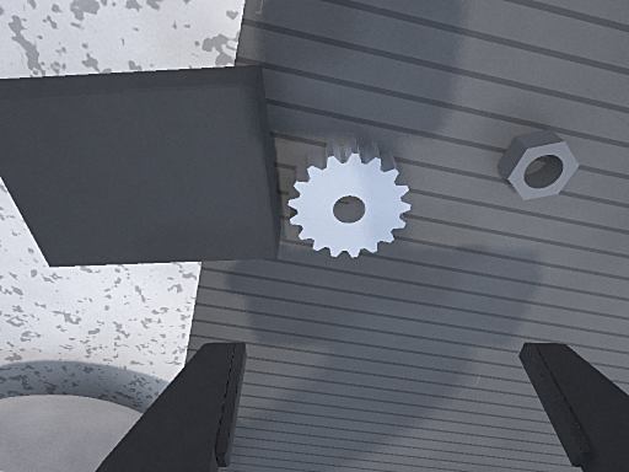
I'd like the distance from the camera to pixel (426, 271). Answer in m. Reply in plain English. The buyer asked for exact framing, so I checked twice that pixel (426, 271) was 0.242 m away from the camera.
0.242 m from the camera.
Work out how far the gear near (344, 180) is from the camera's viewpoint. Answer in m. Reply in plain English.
It's 0.188 m away.
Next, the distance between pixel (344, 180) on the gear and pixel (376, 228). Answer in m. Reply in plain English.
I get 0.031 m.
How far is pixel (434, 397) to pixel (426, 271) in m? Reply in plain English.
Straight line: 0.126 m.
